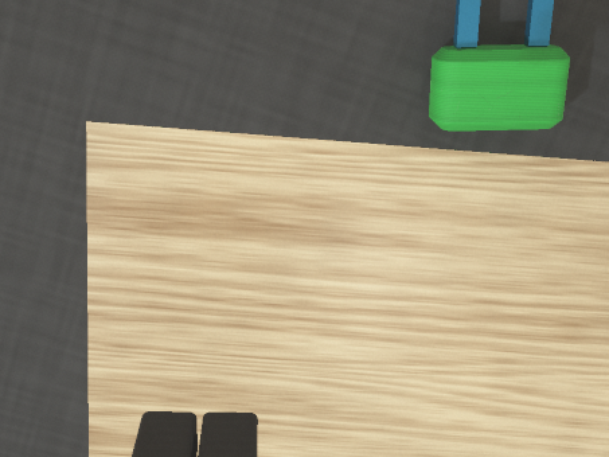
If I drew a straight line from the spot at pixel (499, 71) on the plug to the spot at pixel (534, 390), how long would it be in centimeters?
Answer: 13
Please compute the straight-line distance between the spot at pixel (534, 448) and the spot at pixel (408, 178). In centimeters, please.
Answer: 12.6
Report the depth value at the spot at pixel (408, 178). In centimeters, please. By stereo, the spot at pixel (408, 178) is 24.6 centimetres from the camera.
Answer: 24.6
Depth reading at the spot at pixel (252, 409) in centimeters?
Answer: 27.7
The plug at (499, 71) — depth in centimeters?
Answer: 21.7
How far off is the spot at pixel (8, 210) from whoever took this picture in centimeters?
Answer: 24.3
